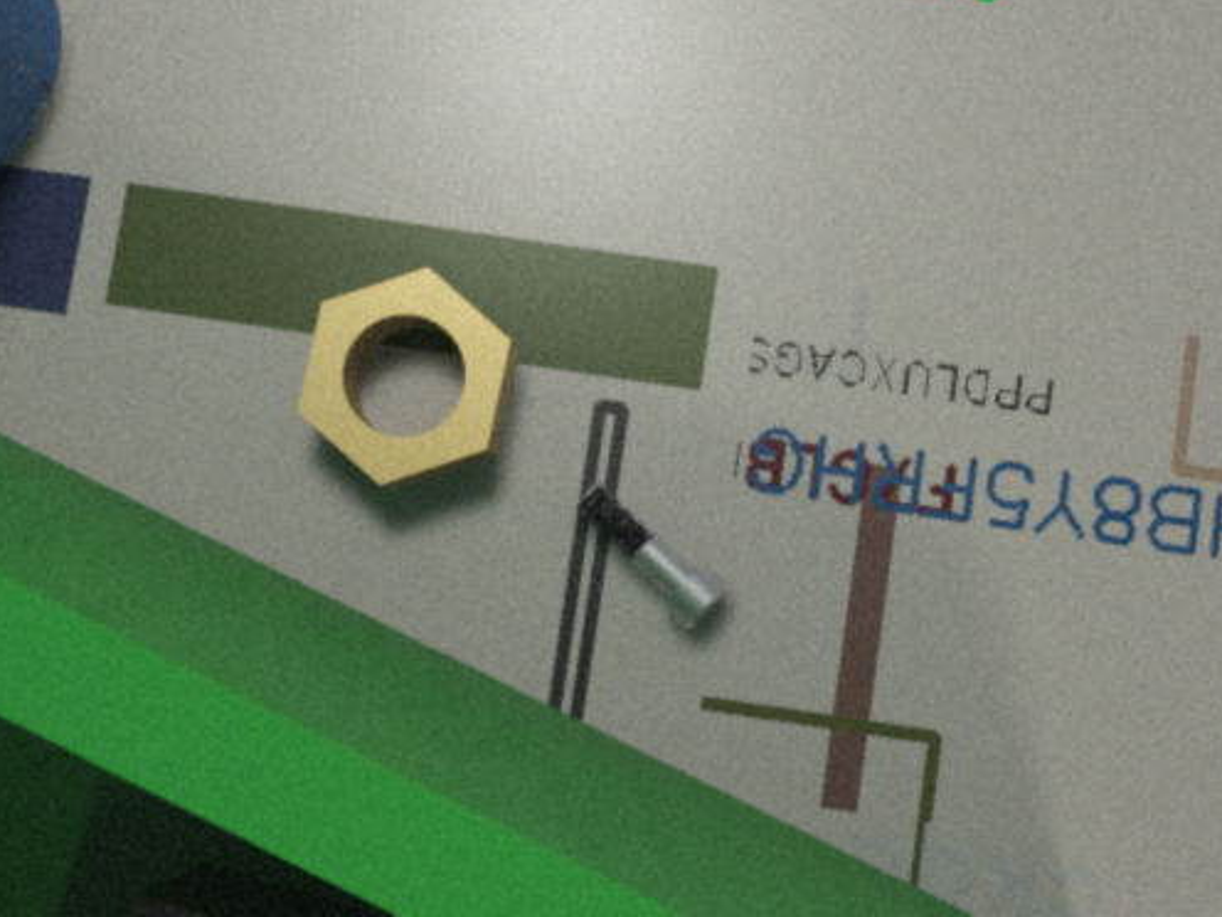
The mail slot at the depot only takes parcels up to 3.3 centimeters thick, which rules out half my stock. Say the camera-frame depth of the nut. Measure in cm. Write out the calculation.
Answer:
Actual span ≈ 4.5 cm
Edge pixels: (324, 305), (493, 455)
Span in the image = √((493 - 324)² + (455 - 305)²) = 226 px
Focal length ≈ 2200 px
Depth = focal length · actual span / span in the image = 2200 · 4.5 / 226 = 43.8 cm
